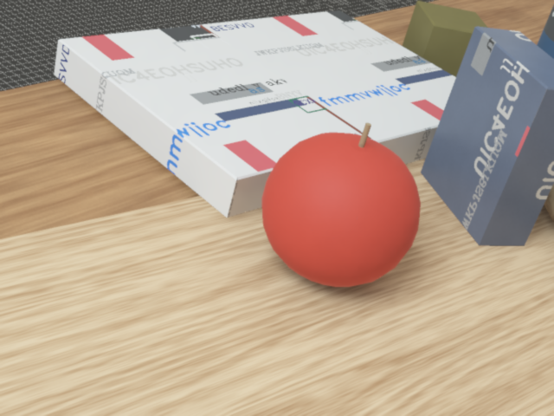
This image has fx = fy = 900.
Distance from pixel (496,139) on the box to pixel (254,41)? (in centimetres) 17 cm
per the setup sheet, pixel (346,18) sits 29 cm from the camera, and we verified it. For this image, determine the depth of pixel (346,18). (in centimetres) 29 cm
